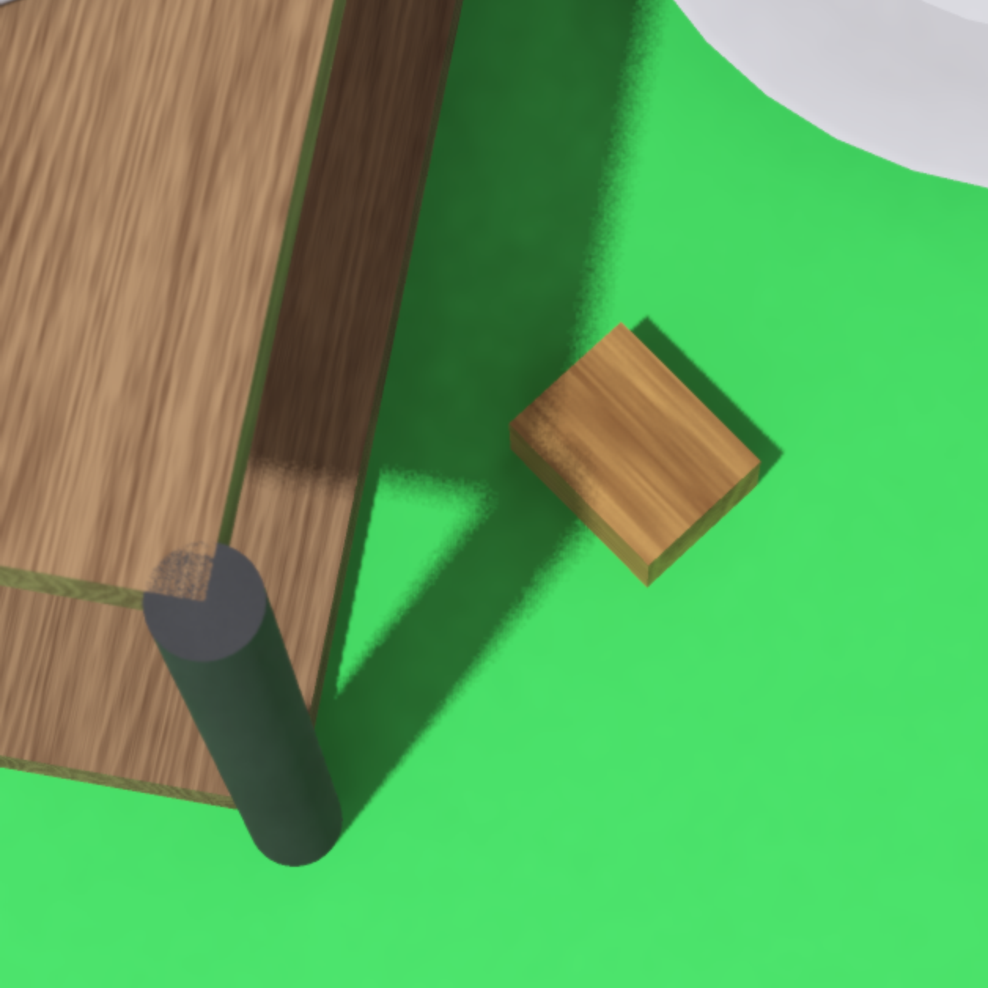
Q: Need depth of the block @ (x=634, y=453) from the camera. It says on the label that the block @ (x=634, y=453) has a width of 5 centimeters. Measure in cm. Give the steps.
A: Real span = 5.0 cm (from the question)
Edge pixels: (559, 378), (708, 529)
Span in the image = √((708 - 559)² + (529 - 378)²) = 212 px
Focal length ≈ 3740 px
Distance from the camera = focal length · real span / span in the image = 3740 · 5.0 / 212 = 88.2 cm
